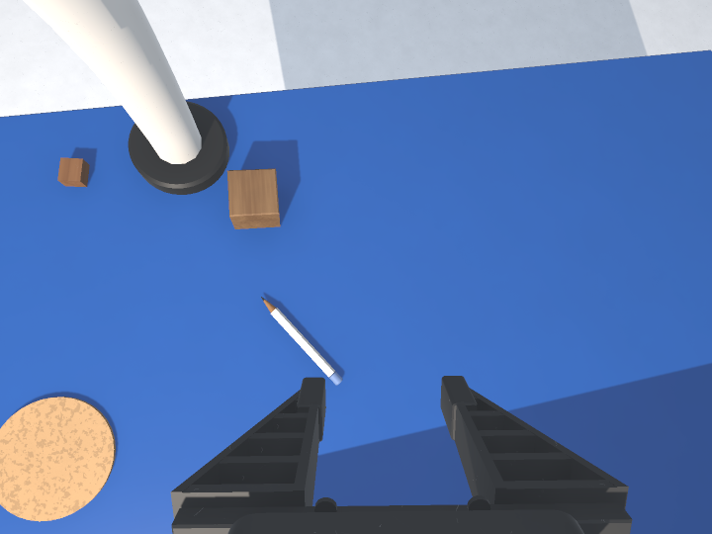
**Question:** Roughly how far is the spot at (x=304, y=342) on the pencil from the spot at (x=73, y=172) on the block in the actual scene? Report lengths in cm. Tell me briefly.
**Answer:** About 26.1cm apart.

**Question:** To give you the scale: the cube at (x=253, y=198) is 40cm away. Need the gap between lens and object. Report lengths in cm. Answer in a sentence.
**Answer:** The camera is 40cm from the cube at (x=253, y=198).

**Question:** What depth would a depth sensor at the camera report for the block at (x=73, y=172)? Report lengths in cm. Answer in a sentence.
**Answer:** It's 41cm away.

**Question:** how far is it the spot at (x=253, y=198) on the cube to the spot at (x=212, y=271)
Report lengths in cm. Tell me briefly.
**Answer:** Straight line: 8.2cm.

